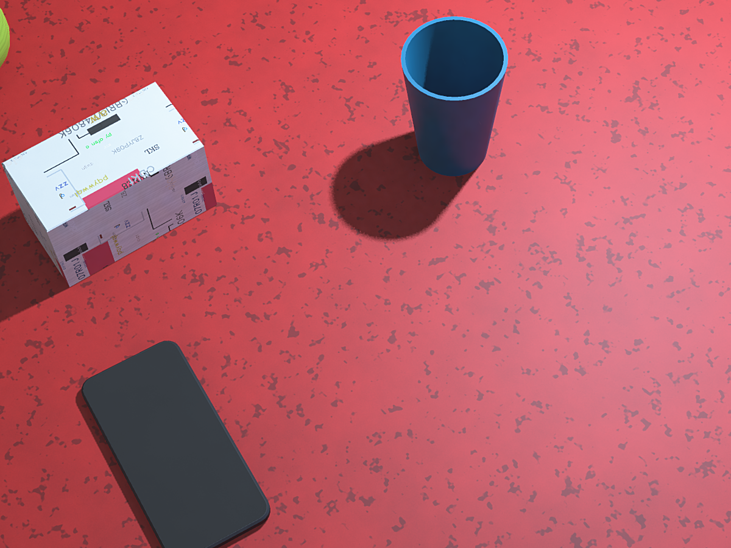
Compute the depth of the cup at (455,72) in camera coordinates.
112.5 cm

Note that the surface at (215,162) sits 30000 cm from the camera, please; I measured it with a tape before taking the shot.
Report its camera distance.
About 116 cm, going by the photo. Is 30000 cm a typo?

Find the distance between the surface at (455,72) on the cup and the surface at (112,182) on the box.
27 cm

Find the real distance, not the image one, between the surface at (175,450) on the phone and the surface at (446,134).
29.9 cm

